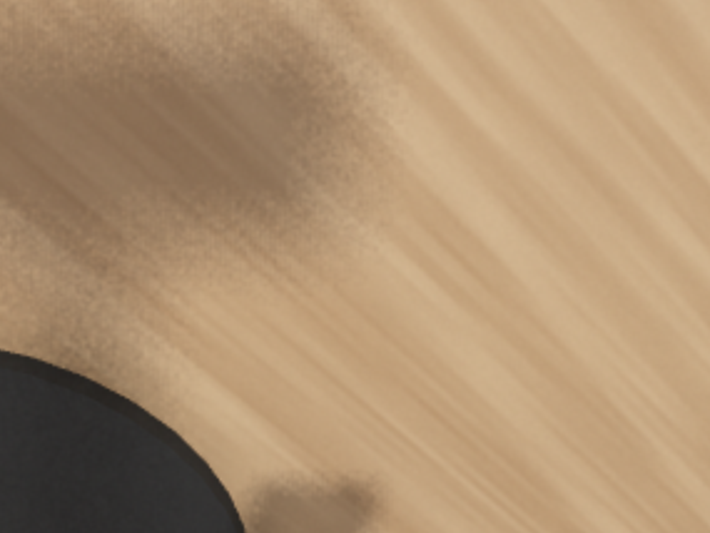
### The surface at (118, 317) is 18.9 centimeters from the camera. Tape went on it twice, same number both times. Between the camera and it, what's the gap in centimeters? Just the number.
18.9

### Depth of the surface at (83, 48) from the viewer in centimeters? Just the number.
16.2

